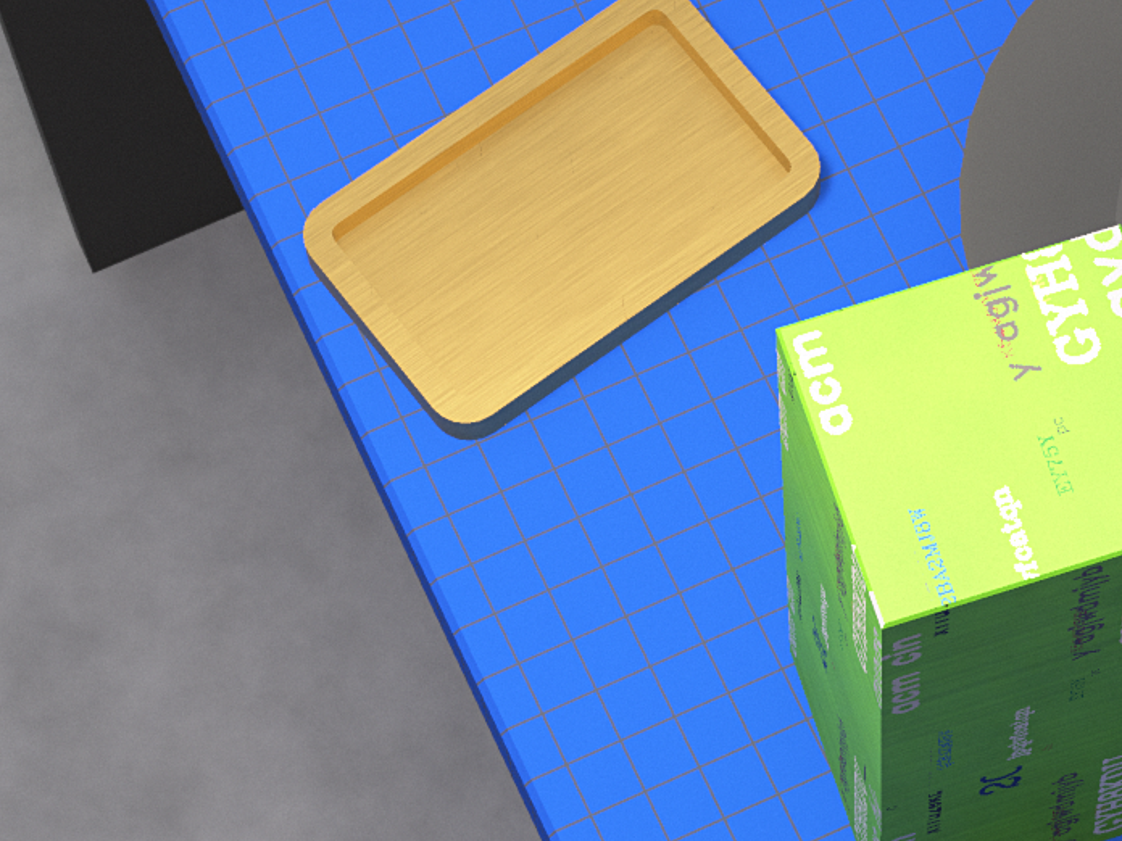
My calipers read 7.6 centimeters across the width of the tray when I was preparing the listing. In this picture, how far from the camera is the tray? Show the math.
Real span ≈ 7.6 cm (as stated)
Edges: (482, 93), (645, 325)
Span in pixels = √((645 - 482)² + (325 - 93)²) = 284 px
Focal length ≈ 4960 px
Depth = focal length · real span / span in pixels = 4960 · 7.6 / 284 = 132.7 cm
